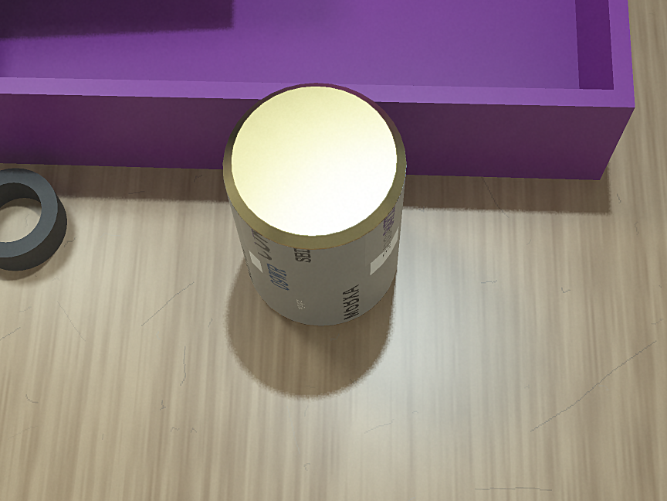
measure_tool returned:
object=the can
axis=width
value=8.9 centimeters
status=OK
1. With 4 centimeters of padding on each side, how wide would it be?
16.9 centimeters
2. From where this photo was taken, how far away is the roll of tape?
69.4 centimeters
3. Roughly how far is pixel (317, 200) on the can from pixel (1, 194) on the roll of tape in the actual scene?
25 centimeters
